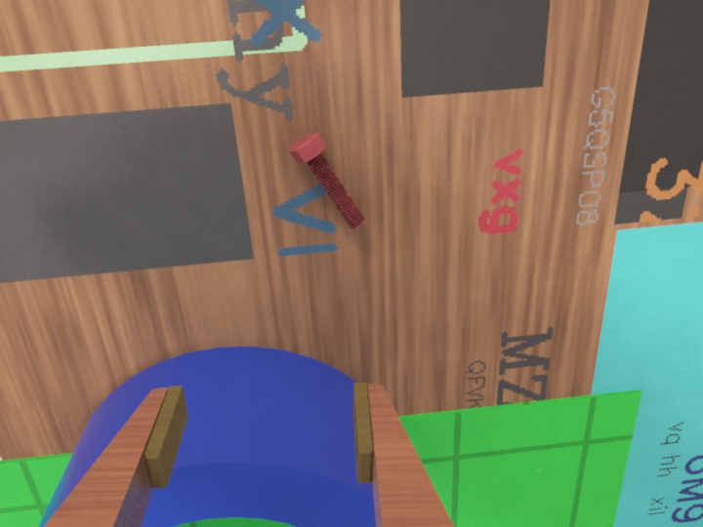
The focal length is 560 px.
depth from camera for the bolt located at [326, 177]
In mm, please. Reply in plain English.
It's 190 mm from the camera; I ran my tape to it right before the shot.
It's 190 mm away.

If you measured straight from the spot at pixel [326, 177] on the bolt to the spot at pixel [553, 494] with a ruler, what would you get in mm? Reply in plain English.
I get 201 mm.

